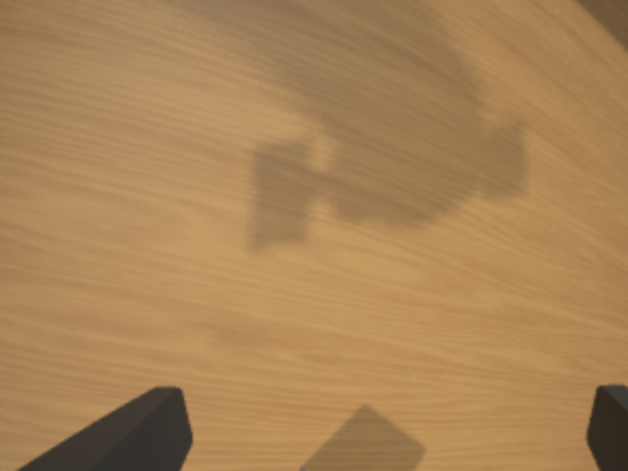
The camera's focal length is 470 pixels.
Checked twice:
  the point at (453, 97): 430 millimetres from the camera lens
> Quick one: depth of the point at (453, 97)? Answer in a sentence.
The point at (453, 97) sits 430 millimetres from the camera.
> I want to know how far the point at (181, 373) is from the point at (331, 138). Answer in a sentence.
From the point at (181, 373) to the point at (331, 138) it is 206 millimetres.
